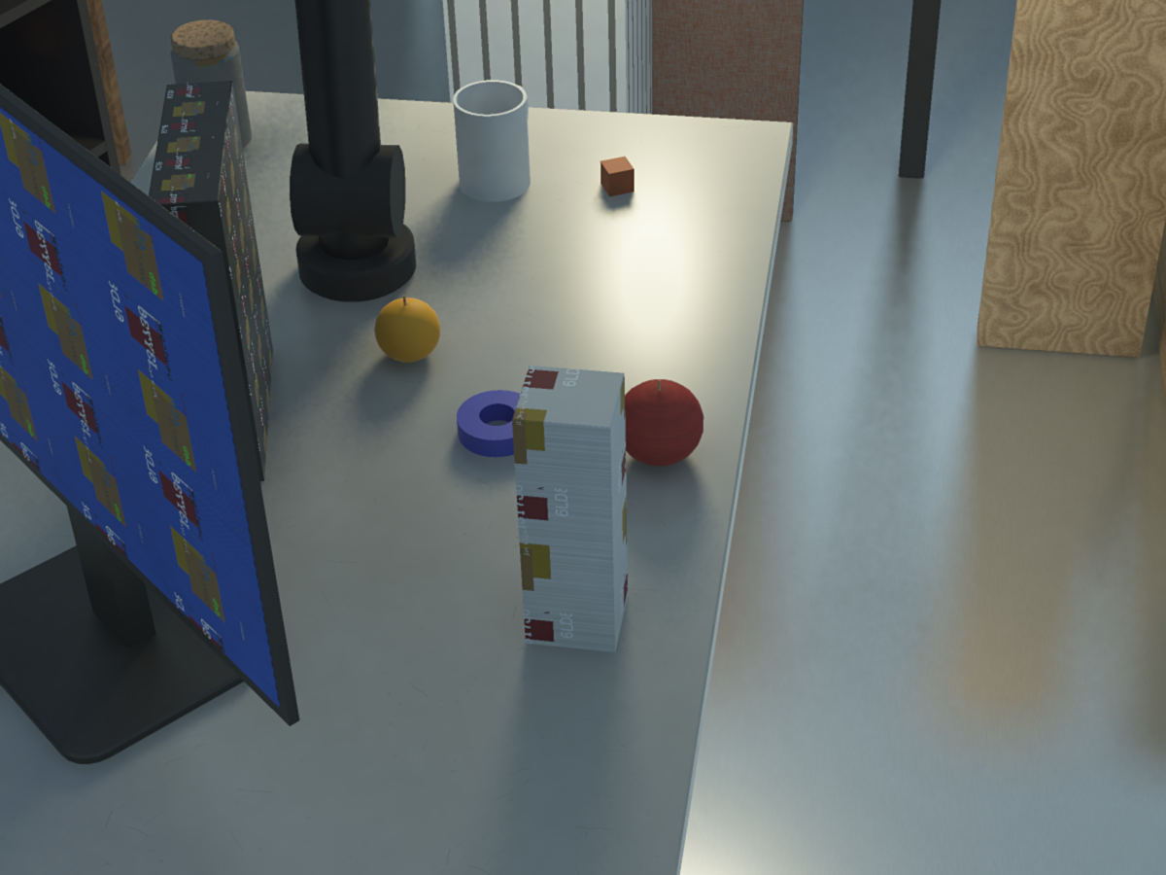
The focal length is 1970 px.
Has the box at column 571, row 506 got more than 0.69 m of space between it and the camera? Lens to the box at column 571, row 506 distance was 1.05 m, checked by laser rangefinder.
yes
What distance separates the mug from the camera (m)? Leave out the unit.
1.46
